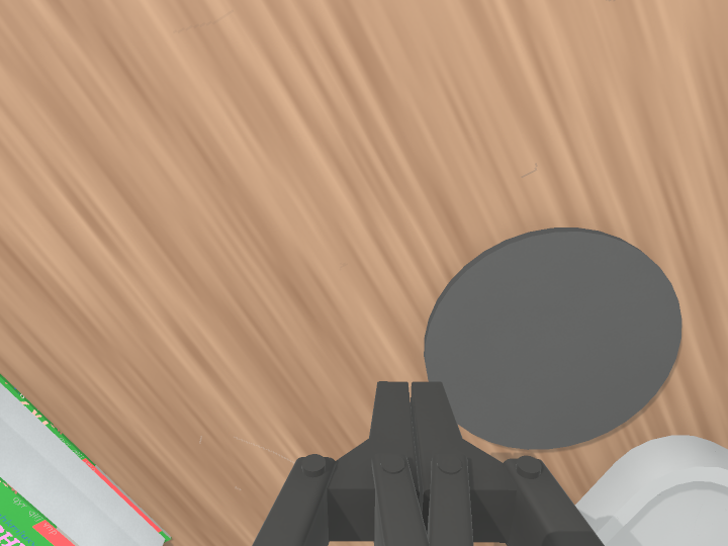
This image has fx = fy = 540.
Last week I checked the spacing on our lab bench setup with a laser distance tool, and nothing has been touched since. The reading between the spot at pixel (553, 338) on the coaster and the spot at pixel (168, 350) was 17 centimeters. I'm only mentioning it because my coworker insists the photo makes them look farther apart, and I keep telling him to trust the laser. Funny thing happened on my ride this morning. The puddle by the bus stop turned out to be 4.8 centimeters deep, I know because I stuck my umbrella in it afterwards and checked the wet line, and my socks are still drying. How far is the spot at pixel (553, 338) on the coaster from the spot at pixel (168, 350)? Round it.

17 centimeters

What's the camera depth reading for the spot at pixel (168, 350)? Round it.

around 24 centimeters

